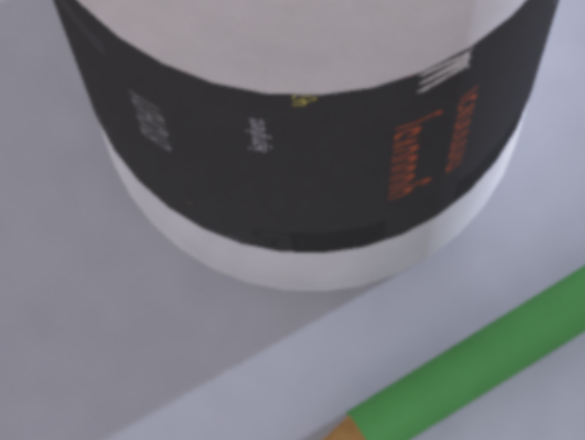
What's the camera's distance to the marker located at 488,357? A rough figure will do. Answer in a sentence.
I'd say 49 centimetres.

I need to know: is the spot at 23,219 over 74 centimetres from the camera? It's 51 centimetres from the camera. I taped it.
No

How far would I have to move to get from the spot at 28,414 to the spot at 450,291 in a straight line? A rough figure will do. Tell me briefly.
Straight line: 9 centimetres.

